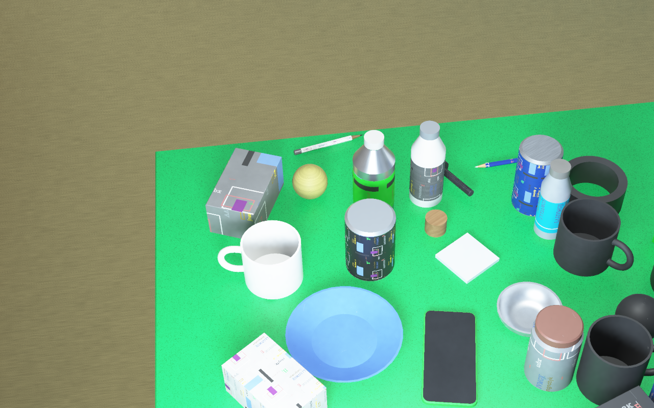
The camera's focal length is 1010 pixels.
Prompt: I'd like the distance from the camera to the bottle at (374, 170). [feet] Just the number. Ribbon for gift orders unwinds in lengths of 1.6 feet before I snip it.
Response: 5

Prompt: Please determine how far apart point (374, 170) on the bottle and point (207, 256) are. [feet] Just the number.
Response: 1

